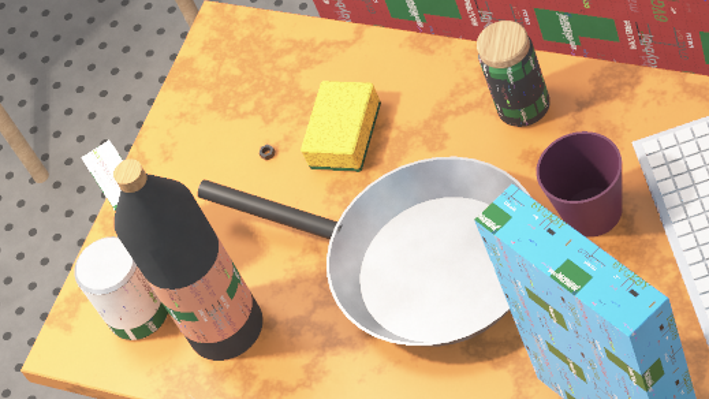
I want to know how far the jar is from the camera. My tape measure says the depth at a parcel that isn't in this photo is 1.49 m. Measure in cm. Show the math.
Actual span: about 6.0 cm
Edges: (486, 82), (538, 65)
Span in the image = sqrt((538 - 486)^2 + (82 - 65)^2) = 55 px
Focal length: about 2060 px
Distance = focal length * actual span / span in the image = 2060 * 6.0 / 55 = 224.7 cm
